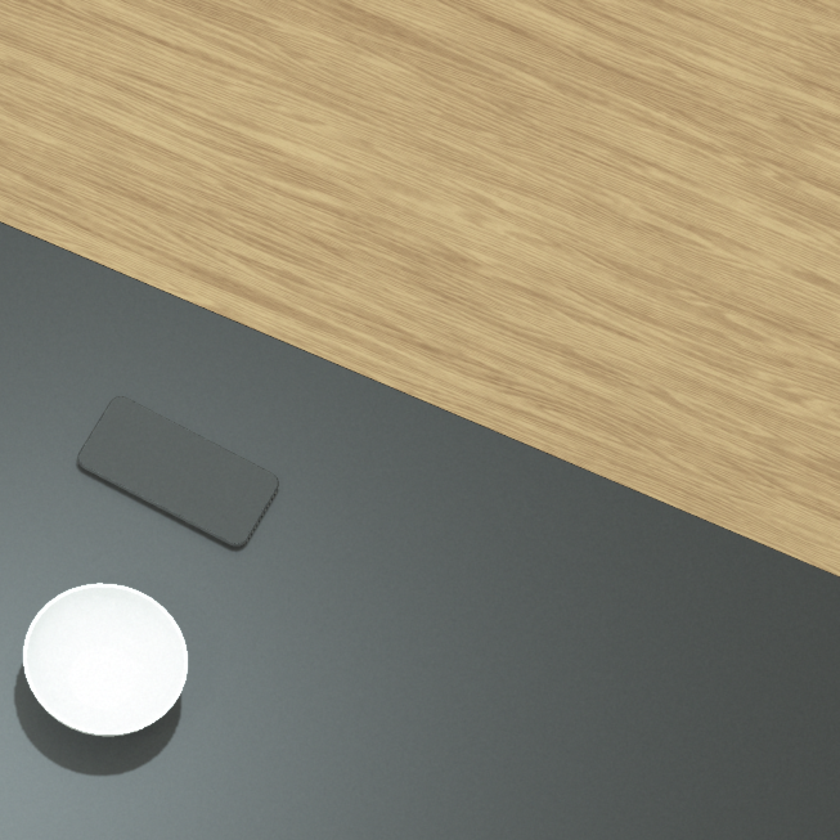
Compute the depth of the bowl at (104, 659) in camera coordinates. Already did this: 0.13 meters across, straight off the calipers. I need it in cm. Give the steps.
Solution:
True span = 13.0 cm (from the question)
Opposite edges: (23, 659), (187, 659)
Apparent span = 187 - 23 = 164 px
Focal length ≈ 4690 px
Distance from the camera = focal length · true span / apparent span = 4690 · 13.0 / 164 = 371.8 cm
